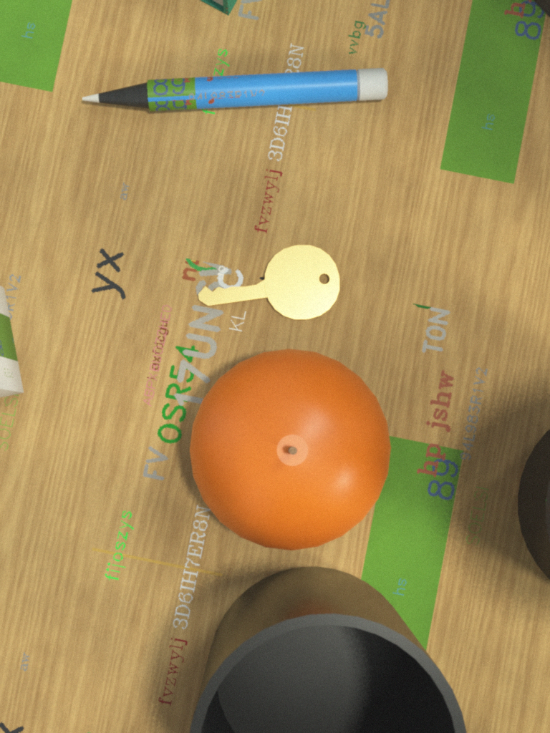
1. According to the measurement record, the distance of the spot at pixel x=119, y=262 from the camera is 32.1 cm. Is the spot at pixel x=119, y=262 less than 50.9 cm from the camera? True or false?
True
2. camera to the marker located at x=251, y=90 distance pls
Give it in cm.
31.6 cm
